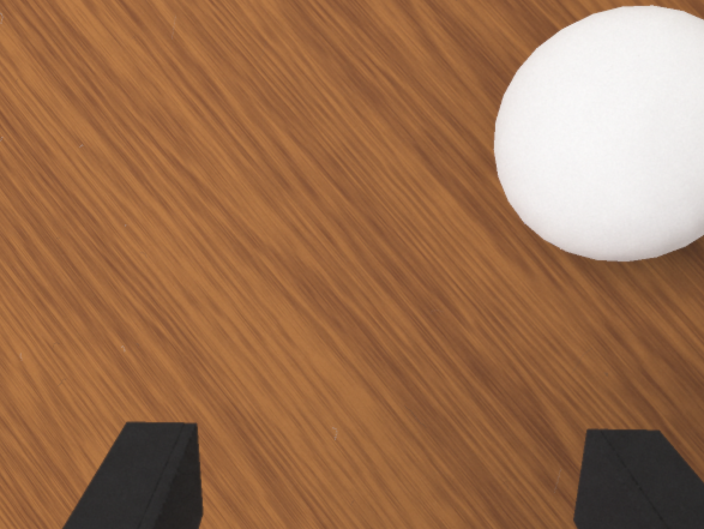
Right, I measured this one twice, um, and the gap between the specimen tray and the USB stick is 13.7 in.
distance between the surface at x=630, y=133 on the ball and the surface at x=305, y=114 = 4.7 in
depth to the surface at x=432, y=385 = 9.1 in
